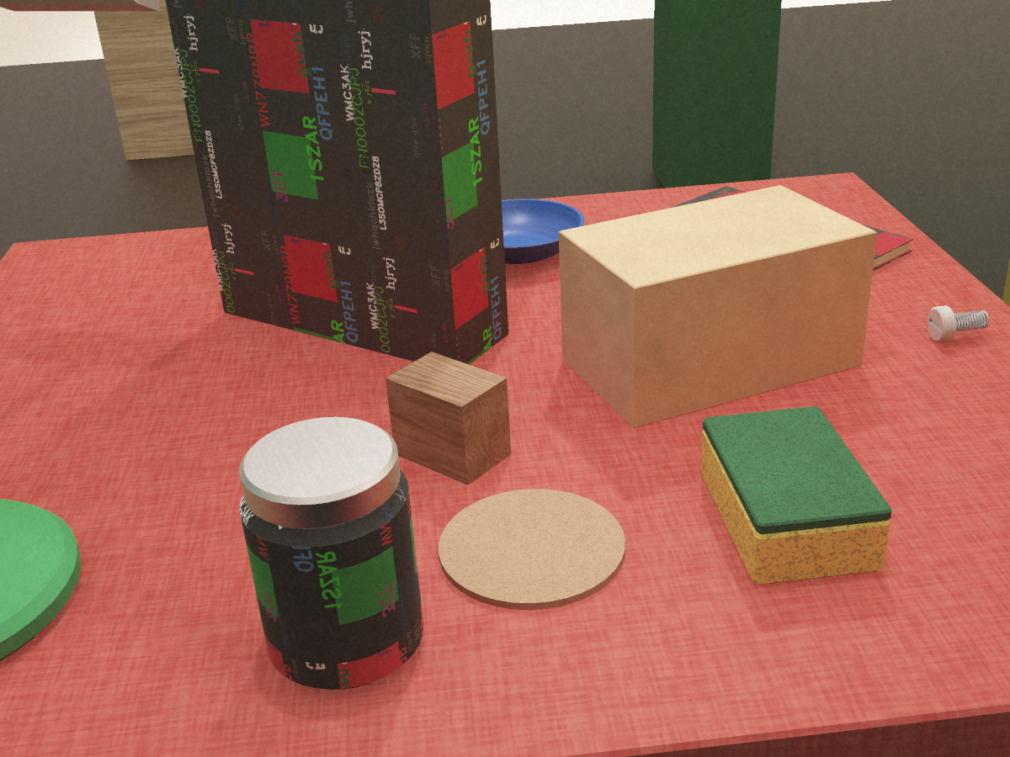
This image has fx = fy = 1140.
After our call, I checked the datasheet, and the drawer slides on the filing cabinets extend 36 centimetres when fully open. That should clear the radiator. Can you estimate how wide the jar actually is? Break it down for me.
Depth ≈ 46.5 cm
Edge pixels: (252, 569), (413, 537)
Span in pixels = sqrt((413 - 252)^2 + (569 - 537)^2) = 164 px
True span = depth * span in pixels / focal length = 46.5 * 164 / 1140 = 6.7 cm
